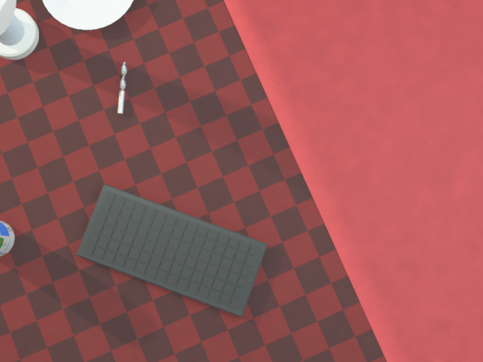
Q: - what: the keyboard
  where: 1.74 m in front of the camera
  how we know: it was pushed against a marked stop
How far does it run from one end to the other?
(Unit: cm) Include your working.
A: Depth = 174.0 cm, as given
Opposite edges: (91, 219), (254, 280)
Apparent size = sqrt((254 - 91)^2 + (280 - 219)^2) = 174 px
Focal length ≈ 930 px
Physical size = depth * apparent size / focal length = 174.0 * 174 / 930 = 32.6 cm
